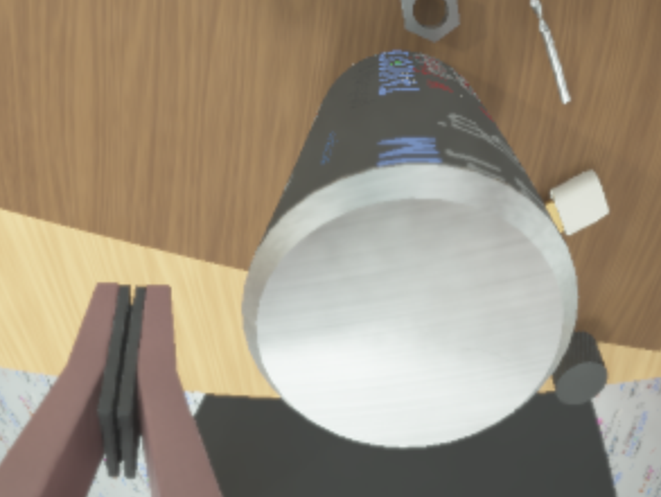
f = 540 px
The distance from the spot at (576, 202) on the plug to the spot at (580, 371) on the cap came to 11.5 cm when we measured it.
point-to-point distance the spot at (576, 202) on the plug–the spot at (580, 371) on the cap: 11.5 cm
